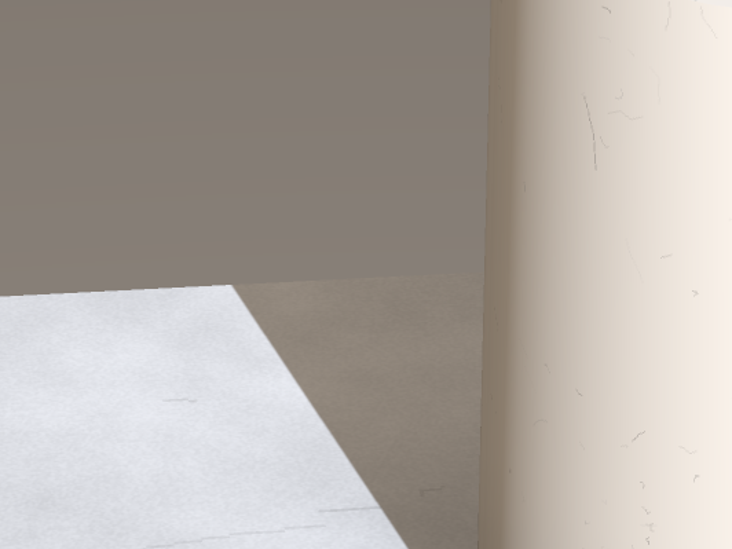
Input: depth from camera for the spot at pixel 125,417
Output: ~50.3 cm
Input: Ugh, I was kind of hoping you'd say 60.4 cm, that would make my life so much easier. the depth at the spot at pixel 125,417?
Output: ~50.3 cm
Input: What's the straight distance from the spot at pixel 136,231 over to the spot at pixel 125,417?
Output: ~190.6 cm
